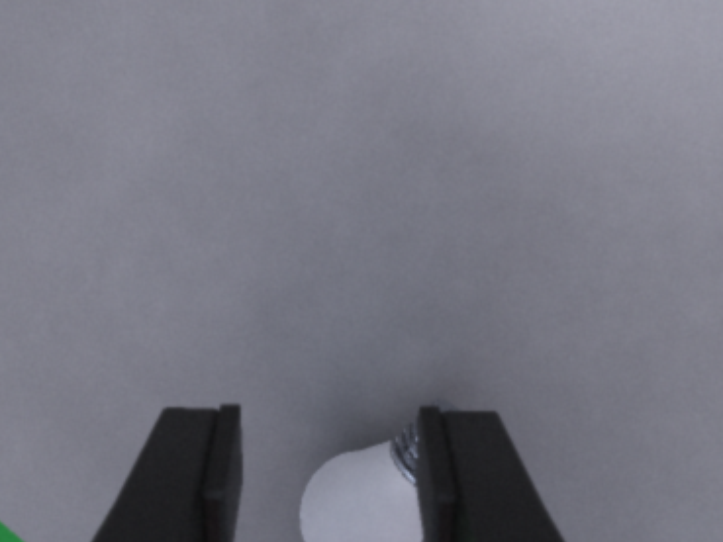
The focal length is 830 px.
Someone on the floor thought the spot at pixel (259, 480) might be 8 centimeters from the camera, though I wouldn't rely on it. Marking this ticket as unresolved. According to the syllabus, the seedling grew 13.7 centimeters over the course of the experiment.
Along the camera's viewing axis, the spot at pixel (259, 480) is 17.2 centimeters out.
